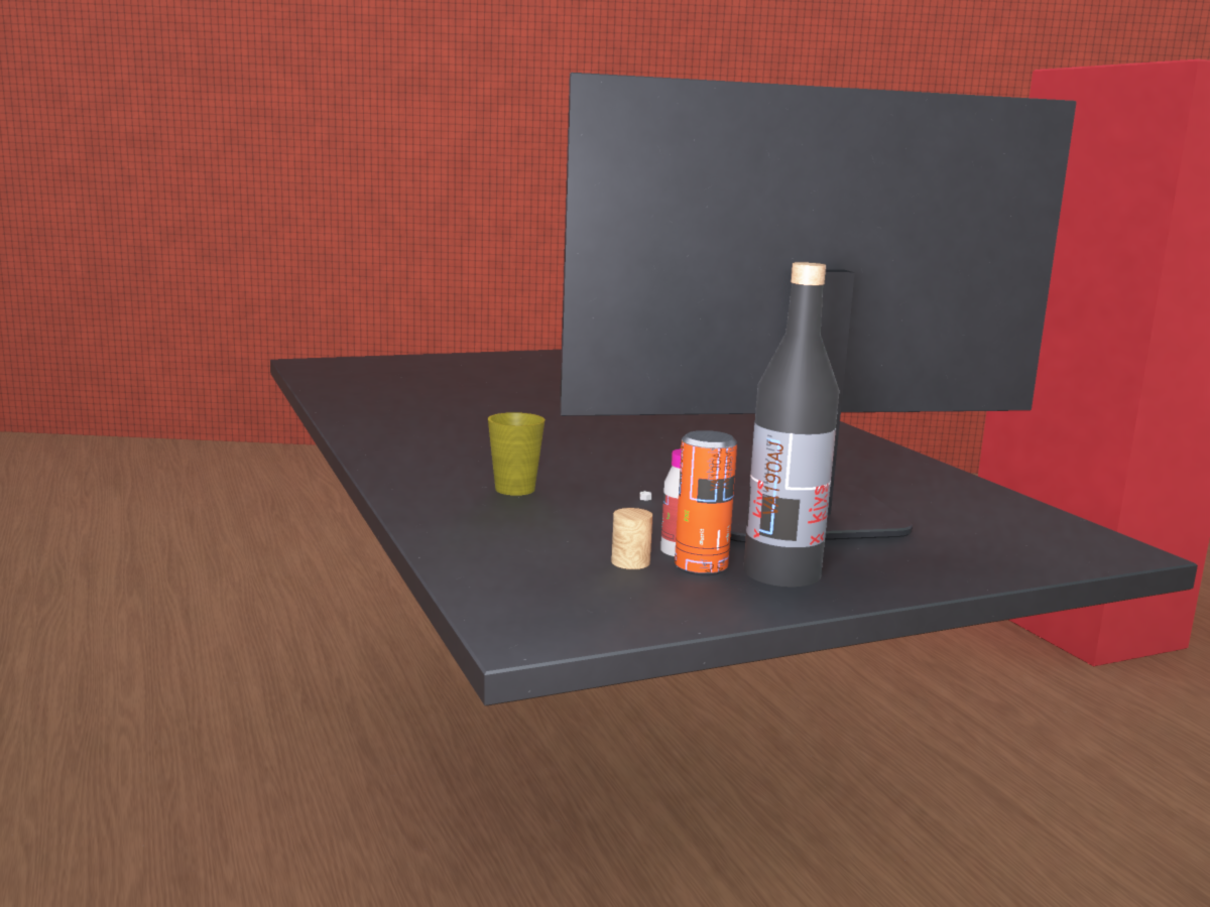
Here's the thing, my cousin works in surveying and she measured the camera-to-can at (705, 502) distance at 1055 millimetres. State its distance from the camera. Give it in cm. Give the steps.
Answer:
Distance from the camera ≈ 105.5 cm (from the question)
There's nothing to calculate: the depth is 105.5 cm.
